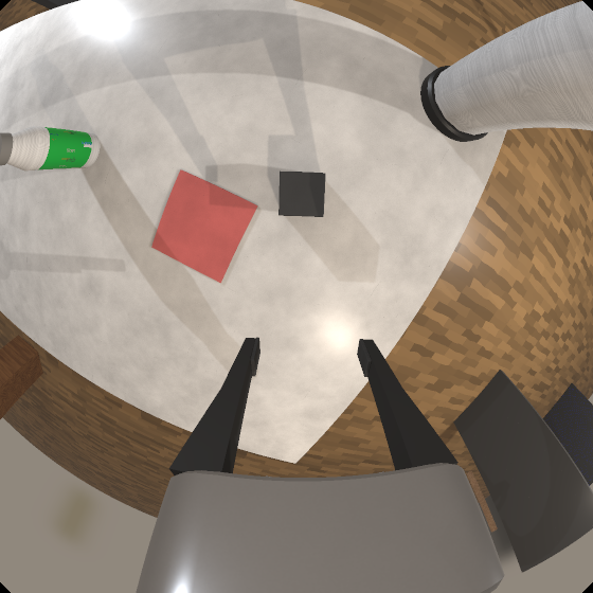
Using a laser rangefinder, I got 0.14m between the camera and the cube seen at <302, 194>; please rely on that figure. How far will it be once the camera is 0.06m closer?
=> 0.08m.
